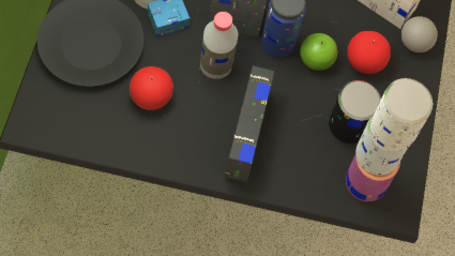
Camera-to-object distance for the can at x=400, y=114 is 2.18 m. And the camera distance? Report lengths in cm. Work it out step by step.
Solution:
Distance ≈ 218.0 cm (given)
There's nothing to calculate: the depth is 218.0 cm.
